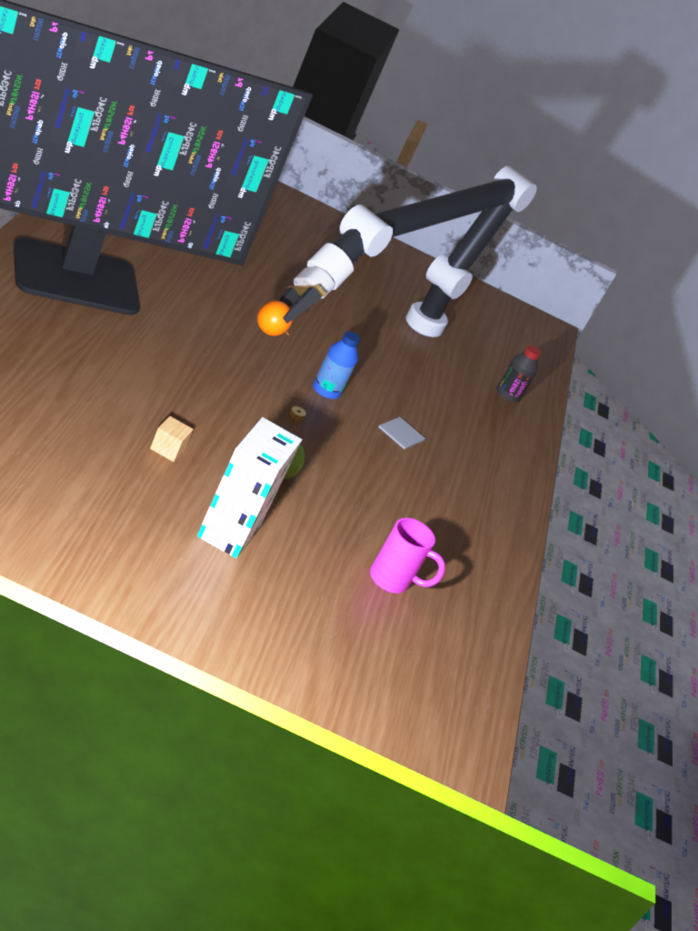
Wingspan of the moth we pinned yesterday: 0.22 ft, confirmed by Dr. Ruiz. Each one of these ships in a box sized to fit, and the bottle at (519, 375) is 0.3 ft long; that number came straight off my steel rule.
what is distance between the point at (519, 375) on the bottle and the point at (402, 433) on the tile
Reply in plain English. Going straight from the point at (519, 375) on the bottle to the point at (402, 433) on the tile covers 0.9 ft.
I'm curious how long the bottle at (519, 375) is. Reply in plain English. The span of the bottle at (519, 375) along its longest direction is 0.3 ft.
